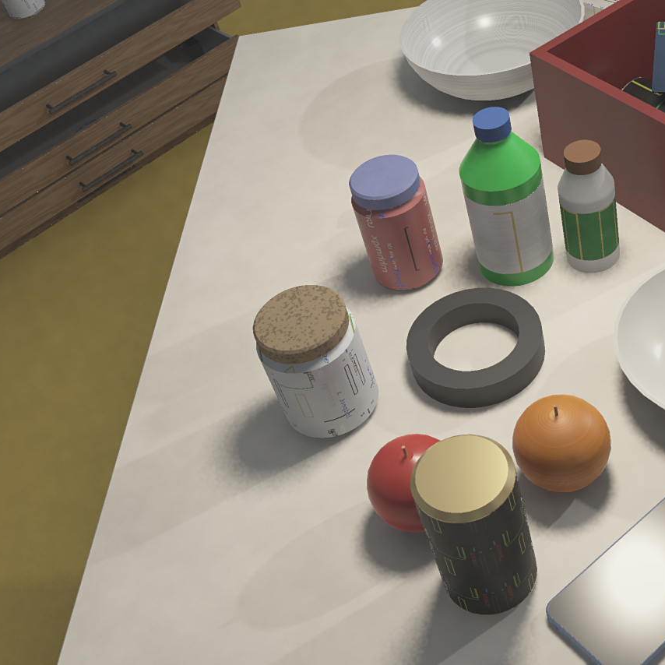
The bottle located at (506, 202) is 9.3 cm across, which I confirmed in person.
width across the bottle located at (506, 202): 9.3 cm
